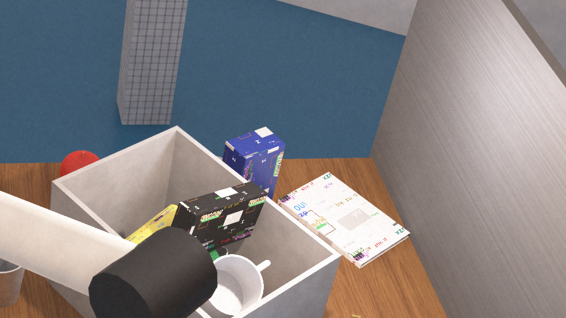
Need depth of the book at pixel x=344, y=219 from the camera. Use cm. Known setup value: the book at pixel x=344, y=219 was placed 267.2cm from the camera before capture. 267.2cm
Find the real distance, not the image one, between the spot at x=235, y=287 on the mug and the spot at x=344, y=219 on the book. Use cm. 59.4cm
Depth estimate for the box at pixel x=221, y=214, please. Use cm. 212.5cm
